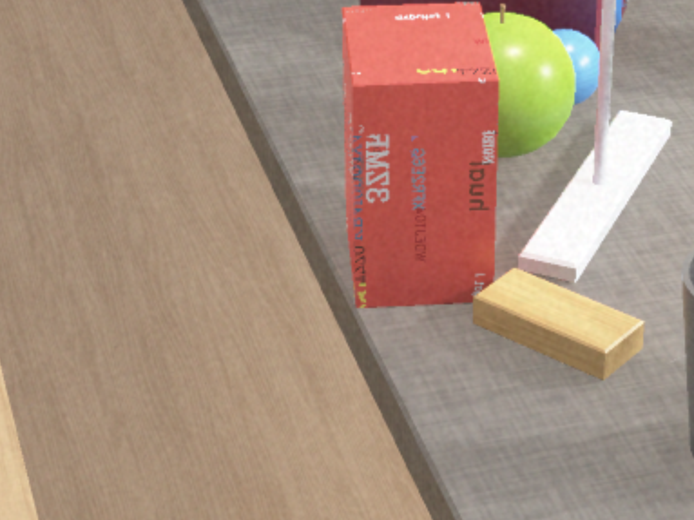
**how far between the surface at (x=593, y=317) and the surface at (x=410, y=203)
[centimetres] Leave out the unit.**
10

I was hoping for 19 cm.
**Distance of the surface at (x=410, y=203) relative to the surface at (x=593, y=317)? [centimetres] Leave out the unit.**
10

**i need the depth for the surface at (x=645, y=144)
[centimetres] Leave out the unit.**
114

